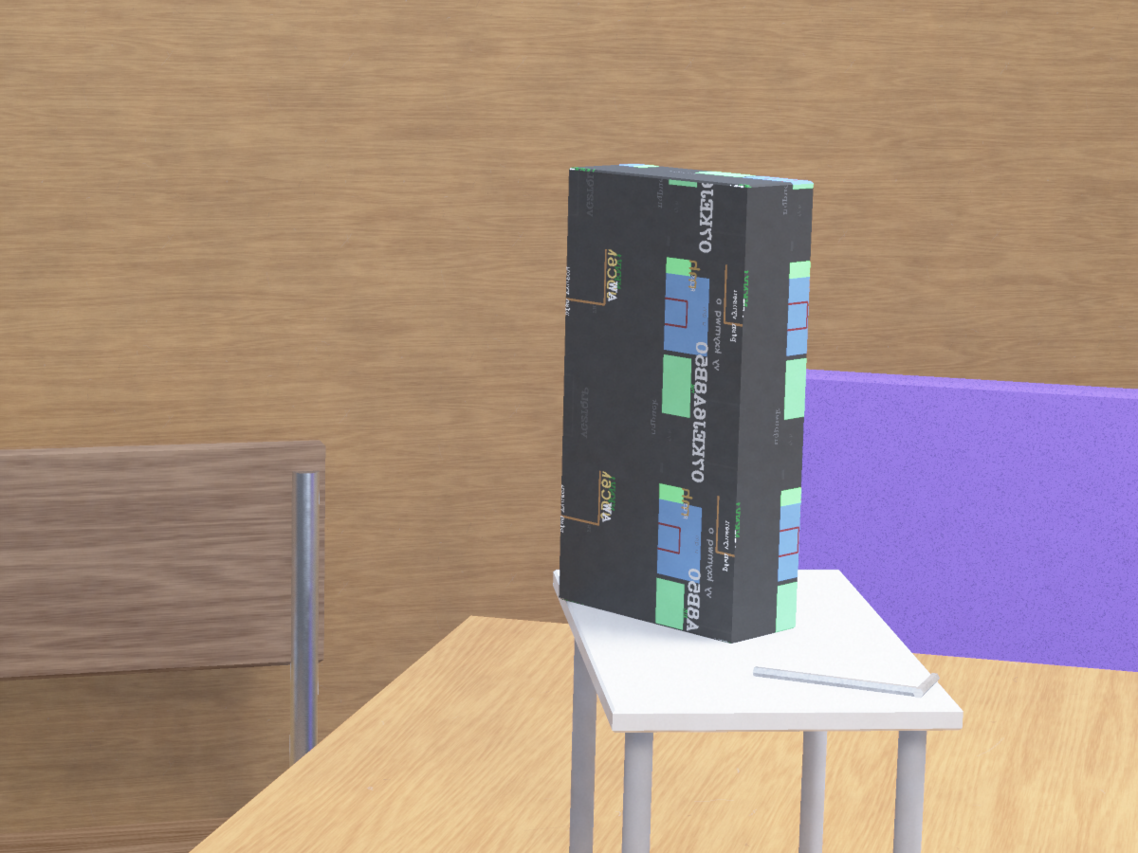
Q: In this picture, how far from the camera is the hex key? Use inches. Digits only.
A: 36.8
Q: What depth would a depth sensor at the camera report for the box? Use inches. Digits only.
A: 39.1
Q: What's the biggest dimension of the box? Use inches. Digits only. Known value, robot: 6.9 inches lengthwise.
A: 6.9
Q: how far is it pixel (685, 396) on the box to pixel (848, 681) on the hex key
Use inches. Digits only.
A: 5.1
